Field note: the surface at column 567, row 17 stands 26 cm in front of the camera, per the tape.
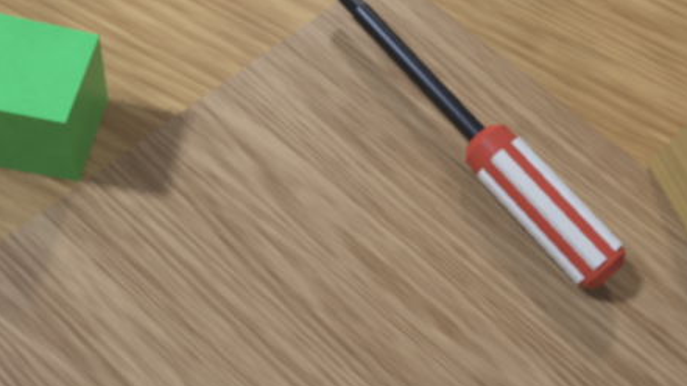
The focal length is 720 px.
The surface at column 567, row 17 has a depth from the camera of 26 cm.
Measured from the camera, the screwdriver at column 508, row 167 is 20 cm away.
